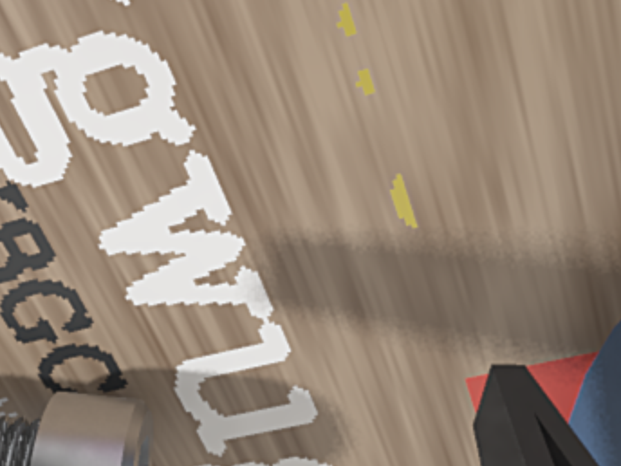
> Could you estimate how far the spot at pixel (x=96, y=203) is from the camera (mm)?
130mm
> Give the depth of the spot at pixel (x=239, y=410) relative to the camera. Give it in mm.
152mm
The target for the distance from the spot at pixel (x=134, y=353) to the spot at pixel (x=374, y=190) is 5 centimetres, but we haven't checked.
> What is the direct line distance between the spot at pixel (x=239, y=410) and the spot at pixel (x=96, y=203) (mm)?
45mm
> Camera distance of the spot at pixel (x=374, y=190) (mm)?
128mm
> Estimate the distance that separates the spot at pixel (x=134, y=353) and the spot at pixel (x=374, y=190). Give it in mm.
49mm
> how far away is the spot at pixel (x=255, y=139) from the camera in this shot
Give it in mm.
124mm
